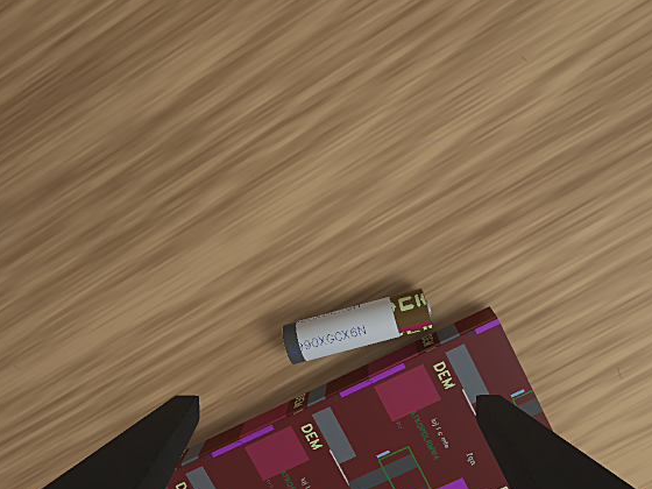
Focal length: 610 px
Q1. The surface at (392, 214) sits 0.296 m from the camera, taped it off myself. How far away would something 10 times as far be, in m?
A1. Going by the figure you gave, it's 2.96 m.

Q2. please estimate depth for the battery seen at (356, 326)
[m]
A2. 0.286 m from the camera.

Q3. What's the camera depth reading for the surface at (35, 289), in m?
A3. 0.314 m from the camera.

